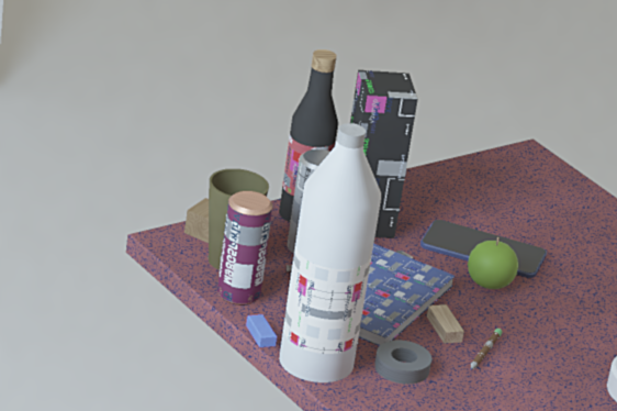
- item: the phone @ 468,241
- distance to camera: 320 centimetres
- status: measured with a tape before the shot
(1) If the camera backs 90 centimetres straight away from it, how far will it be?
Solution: 410 centimetres
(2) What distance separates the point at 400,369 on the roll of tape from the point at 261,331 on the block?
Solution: roughly 17 centimetres
